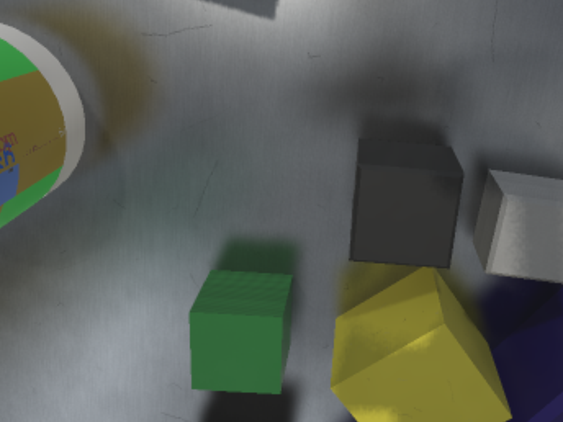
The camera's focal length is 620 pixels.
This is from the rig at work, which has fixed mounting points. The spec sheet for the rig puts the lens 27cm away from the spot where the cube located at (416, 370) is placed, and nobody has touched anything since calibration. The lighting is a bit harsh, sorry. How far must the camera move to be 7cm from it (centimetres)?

20cm

